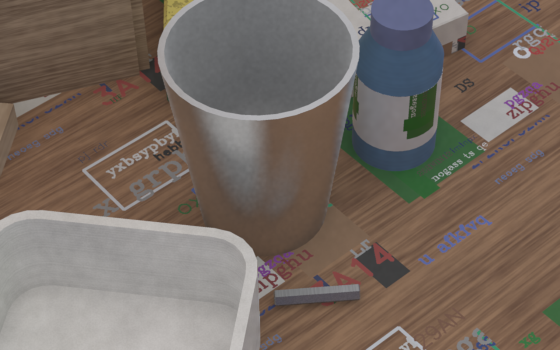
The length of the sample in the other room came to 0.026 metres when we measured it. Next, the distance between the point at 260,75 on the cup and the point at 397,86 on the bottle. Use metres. 0.067 metres
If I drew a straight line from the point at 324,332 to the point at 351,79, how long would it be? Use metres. 0.122 metres
